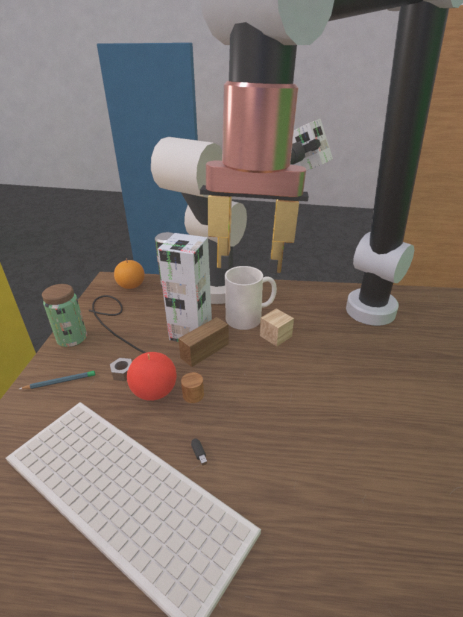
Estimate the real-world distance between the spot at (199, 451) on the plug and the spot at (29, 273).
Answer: Straight line: 279.8 cm.
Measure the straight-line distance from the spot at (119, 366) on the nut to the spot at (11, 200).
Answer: It's about 434.4 cm.
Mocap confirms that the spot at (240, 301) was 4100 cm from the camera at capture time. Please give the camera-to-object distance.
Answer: 4100 cm can't be right. It looks like about 79.1 cm.
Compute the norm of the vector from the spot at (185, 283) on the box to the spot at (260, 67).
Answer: Somewhere around 41.7 cm.
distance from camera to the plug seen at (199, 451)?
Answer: Close to 57.3 cm.
